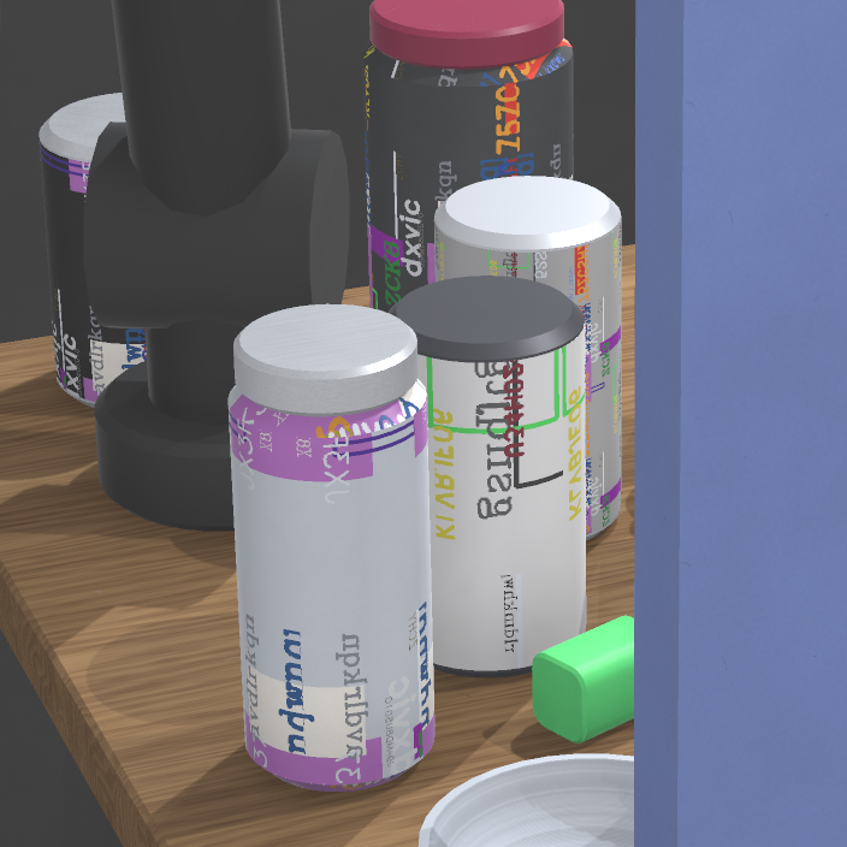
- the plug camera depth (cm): 114
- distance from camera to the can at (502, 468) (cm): 115
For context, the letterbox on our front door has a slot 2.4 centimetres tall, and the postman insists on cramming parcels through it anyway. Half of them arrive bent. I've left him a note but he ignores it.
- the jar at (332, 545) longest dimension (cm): 15
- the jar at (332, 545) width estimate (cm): 6
